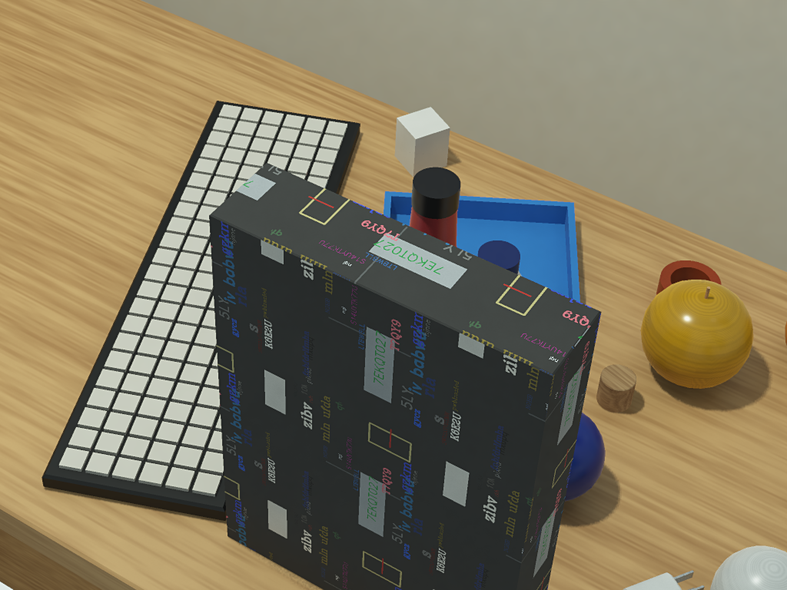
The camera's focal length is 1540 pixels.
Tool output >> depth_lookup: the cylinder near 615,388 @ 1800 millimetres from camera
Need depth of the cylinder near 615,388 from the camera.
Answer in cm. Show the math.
Distance from the camera = 180.0 cm (as stated)
Answer: 180.0 cm
